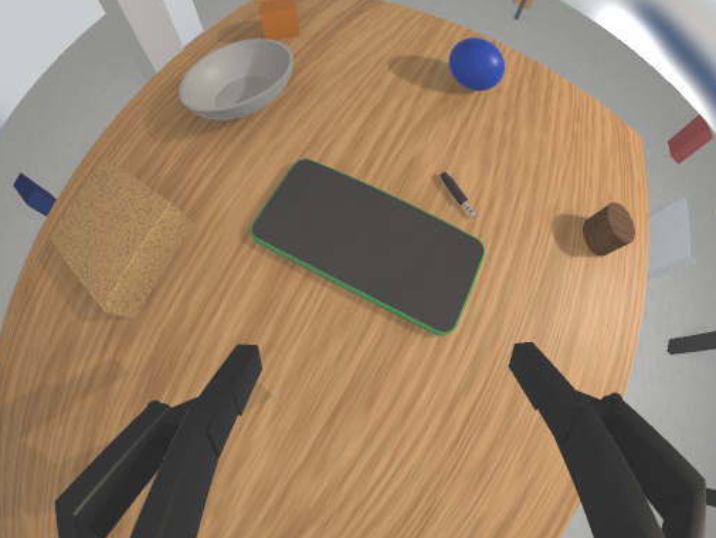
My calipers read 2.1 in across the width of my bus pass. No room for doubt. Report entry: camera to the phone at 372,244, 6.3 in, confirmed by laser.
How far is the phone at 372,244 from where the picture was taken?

Depth: 6.3 in.

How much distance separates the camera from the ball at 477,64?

Depth: 6.8 in.

